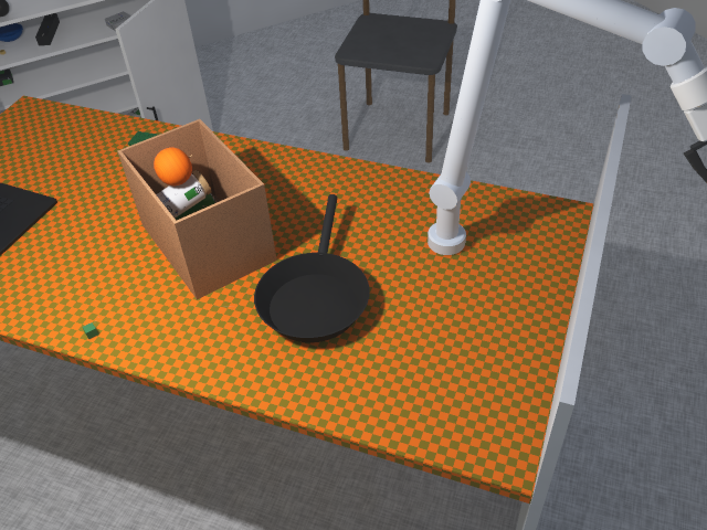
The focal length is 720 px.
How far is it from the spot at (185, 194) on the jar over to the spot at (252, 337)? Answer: ~37.3 cm
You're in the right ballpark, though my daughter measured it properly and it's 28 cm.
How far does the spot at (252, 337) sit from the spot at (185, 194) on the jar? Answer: 28 cm
